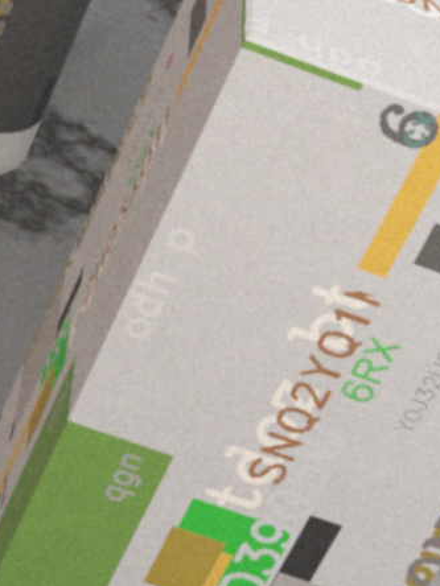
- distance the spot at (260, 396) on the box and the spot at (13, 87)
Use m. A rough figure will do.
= 0.27
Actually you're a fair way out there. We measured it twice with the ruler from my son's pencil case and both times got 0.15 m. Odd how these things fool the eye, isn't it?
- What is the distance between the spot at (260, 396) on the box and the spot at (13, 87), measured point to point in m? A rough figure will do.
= 0.15
